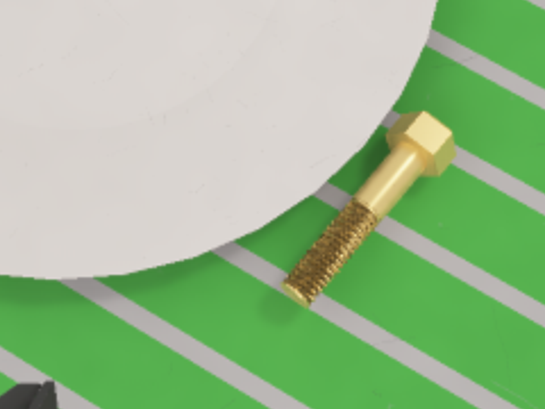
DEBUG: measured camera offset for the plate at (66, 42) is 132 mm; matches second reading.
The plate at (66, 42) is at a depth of 132 mm.
